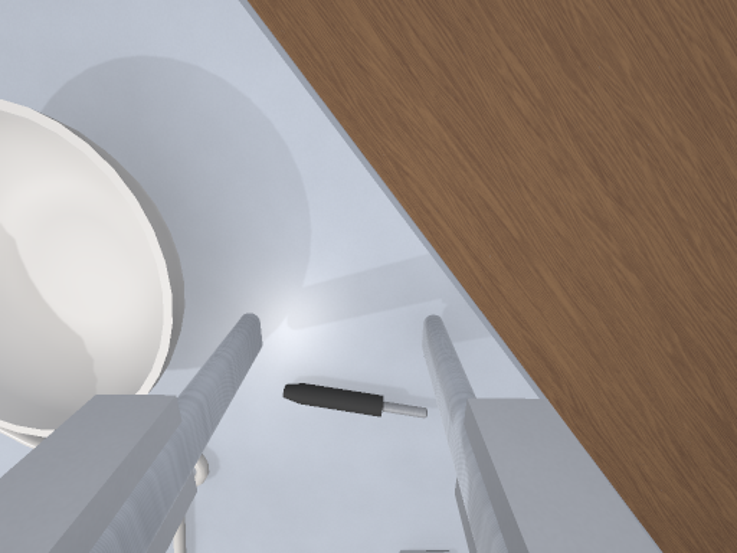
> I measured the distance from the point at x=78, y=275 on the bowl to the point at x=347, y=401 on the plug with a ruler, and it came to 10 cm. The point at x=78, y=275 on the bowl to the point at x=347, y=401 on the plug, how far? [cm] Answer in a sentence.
Measured in 3D, the distance from the point at x=78, y=275 on the bowl to the point at x=347, y=401 on the plug is 10 cm.
